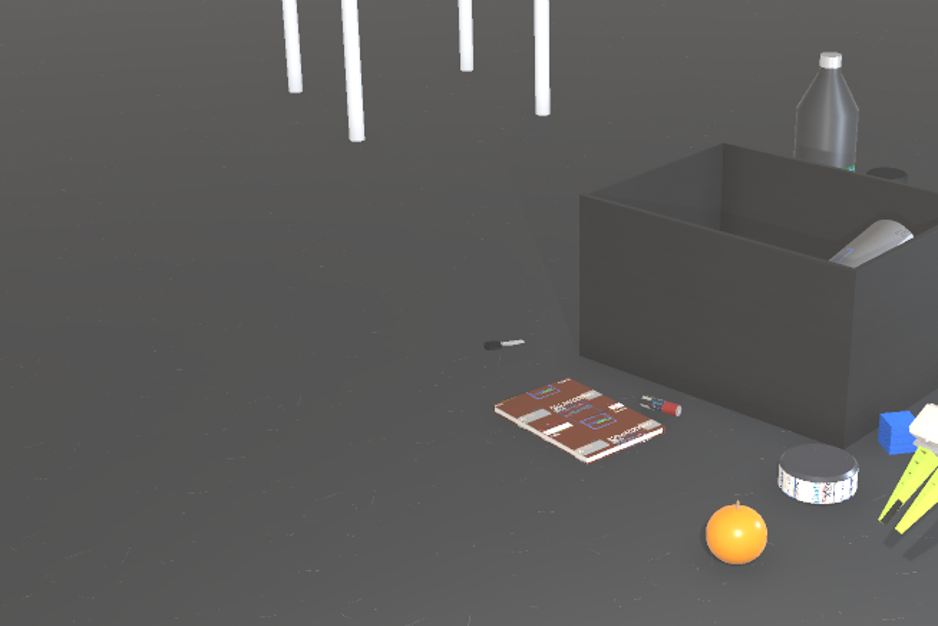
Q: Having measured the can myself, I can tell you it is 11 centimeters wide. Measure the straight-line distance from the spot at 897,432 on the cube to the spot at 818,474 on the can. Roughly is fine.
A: 21 centimeters
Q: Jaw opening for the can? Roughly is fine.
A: 11 centimeters
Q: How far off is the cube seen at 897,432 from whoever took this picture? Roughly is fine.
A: 244 centimeters
